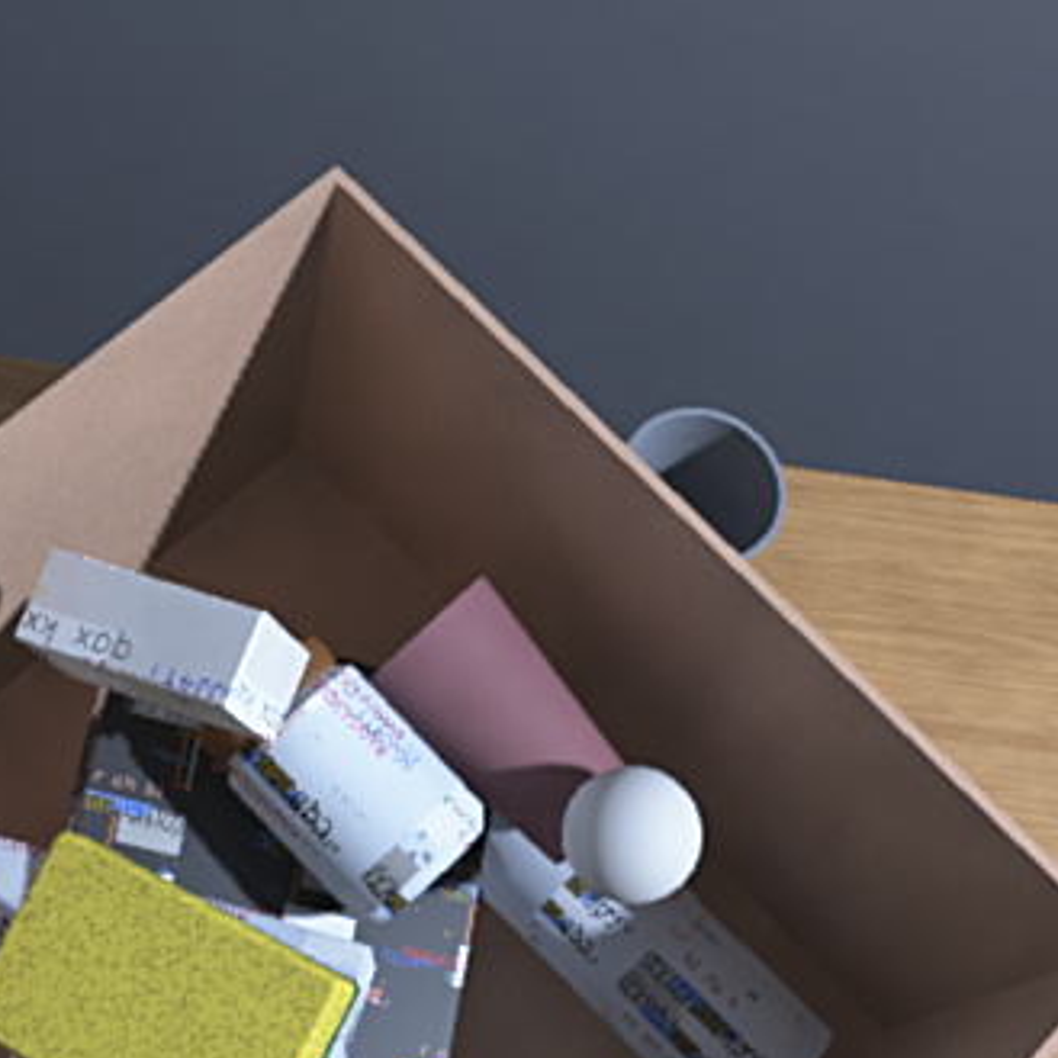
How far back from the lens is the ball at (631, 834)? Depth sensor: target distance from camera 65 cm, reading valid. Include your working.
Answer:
Distance ≈ 65.0 cm (your figure)
So the depth is 65.0 cm.
